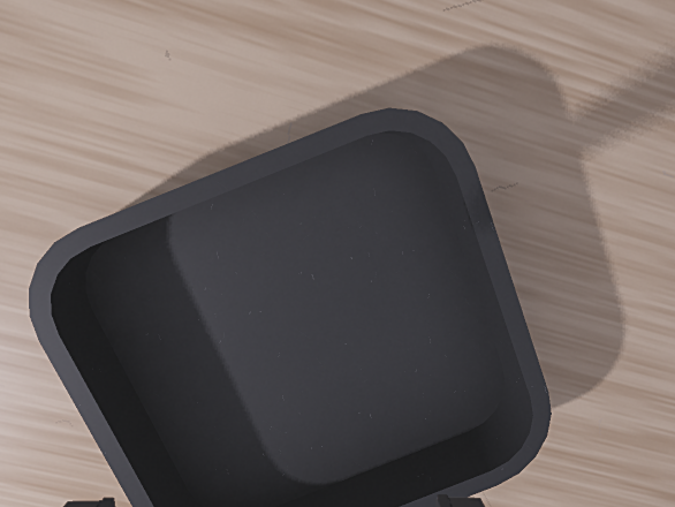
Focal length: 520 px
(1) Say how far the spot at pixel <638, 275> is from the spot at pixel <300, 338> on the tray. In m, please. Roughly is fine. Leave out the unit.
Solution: 0.14
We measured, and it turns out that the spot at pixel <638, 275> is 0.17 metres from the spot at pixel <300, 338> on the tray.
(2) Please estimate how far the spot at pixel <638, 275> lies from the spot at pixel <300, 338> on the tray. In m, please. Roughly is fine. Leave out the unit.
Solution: 0.17
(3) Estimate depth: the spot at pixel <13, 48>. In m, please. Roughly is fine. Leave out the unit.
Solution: 0.22
